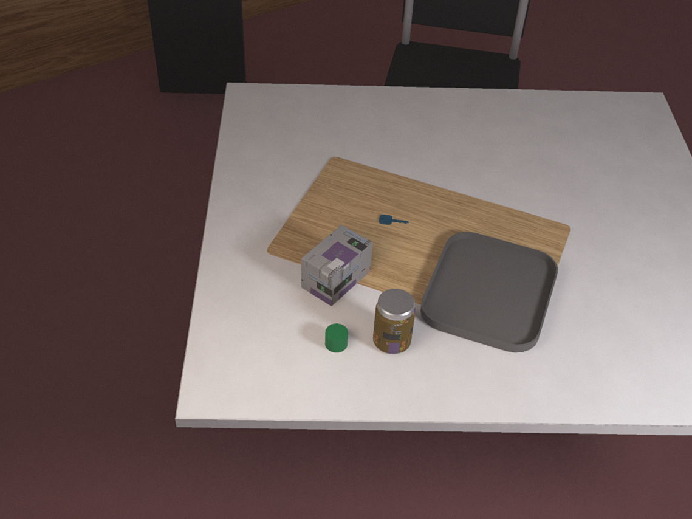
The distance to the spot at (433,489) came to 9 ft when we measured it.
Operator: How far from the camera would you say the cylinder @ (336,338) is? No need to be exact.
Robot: About 6 ft
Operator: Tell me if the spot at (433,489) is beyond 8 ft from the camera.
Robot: Yes
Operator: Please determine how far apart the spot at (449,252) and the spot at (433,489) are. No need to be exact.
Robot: About 4 ft
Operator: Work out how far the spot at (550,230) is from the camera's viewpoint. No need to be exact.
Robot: About 7 ft
